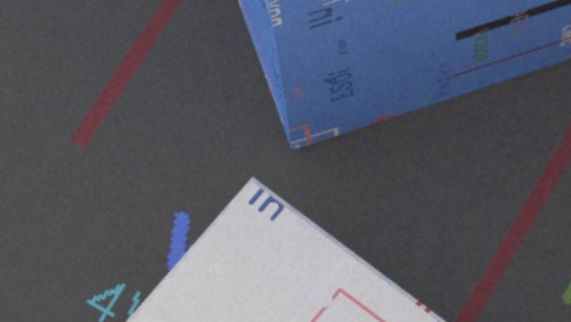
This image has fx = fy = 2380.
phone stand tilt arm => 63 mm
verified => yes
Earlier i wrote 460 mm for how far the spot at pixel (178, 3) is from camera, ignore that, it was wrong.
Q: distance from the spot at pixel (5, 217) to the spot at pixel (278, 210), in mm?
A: about 51 mm
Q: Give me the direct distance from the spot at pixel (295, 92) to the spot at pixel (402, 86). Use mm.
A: about 19 mm
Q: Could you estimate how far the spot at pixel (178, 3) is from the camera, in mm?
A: about 372 mm
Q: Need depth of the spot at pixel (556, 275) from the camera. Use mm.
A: about 352 mm
